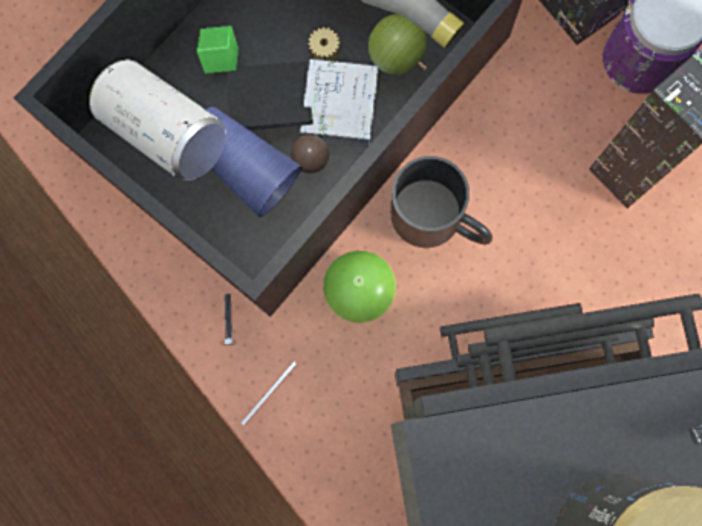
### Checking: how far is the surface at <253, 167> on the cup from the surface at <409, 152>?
About 174 millimetres

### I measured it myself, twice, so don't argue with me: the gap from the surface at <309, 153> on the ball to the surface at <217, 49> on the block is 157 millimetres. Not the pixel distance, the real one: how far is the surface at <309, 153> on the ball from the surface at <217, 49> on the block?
157 millimetres

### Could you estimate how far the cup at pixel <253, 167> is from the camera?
About 891 millimetres

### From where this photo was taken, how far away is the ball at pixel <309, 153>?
About 940 millimetres

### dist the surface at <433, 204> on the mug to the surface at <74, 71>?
About 407 millimetres

